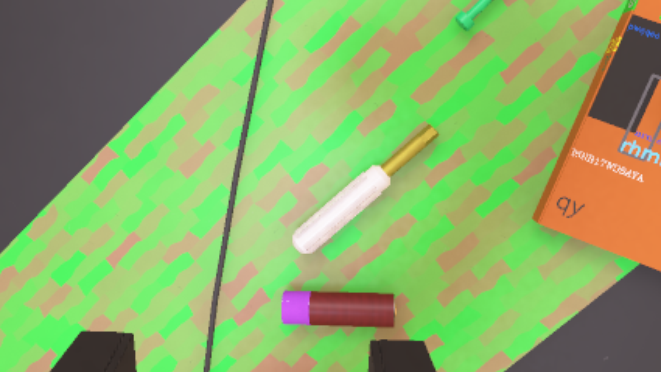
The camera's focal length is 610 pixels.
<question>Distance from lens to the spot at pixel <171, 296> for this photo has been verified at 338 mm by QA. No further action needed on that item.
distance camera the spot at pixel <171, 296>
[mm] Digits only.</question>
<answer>338</answer>
